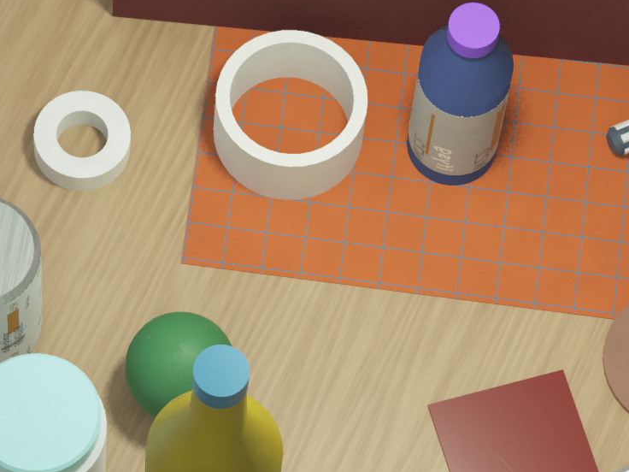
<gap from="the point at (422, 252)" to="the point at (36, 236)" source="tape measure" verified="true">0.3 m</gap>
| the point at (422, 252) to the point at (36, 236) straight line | 0.3 m |
